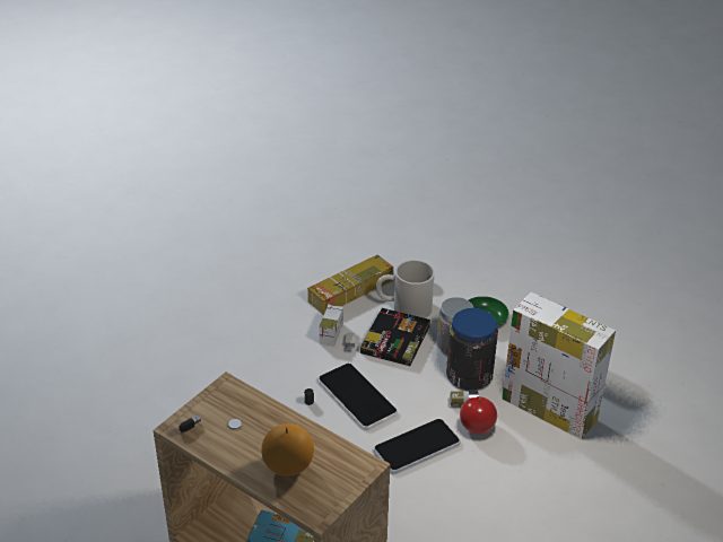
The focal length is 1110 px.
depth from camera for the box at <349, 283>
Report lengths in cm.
221 cm.
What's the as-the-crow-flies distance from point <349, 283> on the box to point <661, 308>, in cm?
62 cm.
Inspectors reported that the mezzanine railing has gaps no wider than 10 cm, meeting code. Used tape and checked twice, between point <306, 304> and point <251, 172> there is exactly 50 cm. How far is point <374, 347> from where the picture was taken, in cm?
208 cm.
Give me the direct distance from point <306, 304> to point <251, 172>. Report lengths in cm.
50 cm.
